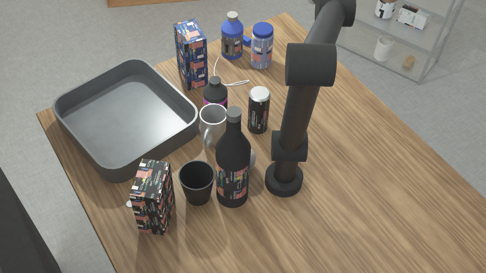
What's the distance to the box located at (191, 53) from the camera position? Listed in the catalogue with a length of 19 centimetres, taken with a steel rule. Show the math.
Real size = 19.0 cm (given)
Endpoints: (188, 19), (195, 88)
Size in pixels = √((195 − 188)² + (88 − 19)²) = 69 px
Focal length ≈ 520 px
Depth = focal length × real size / size in pixels = 520 × 19.0 / 69 = 143.2 cm
